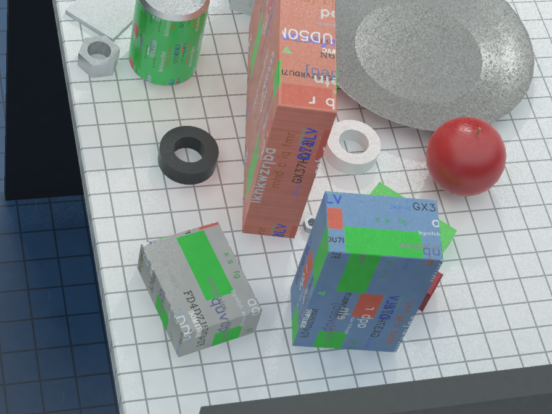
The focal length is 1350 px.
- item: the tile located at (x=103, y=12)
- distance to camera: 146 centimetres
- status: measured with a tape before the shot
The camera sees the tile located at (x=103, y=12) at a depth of 146 centimetres.
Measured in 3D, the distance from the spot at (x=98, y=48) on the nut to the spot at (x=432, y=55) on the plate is 37 centimetres.
